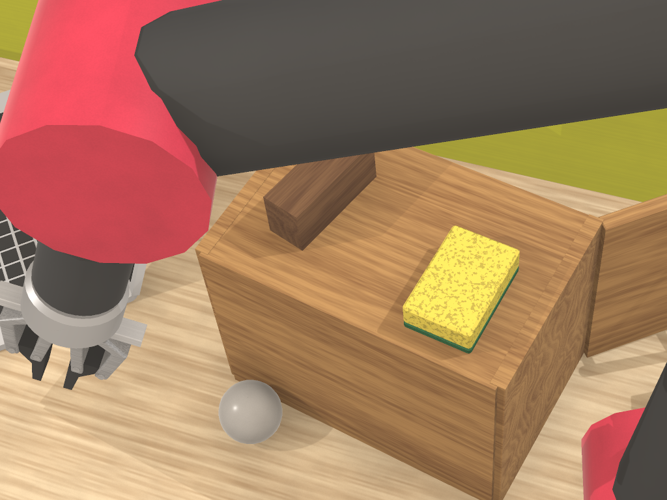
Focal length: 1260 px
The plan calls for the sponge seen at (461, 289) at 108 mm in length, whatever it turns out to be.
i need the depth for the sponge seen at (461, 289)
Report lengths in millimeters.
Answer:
937 mm
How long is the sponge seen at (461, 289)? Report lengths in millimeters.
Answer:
90 mm
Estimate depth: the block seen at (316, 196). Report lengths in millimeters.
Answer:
980 mm
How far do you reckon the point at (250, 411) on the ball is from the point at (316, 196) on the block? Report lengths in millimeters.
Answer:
219 mm
